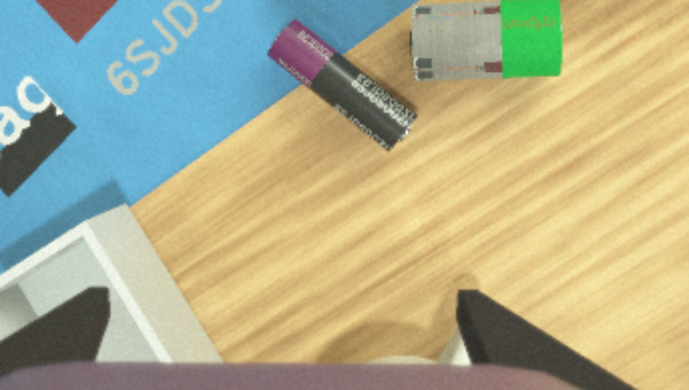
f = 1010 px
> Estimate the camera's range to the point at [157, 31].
469 mm.
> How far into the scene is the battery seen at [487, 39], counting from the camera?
Roughly 416 mm from the viewpoint.
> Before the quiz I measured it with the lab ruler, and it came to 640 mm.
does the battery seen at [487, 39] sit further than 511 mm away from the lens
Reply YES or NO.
YES
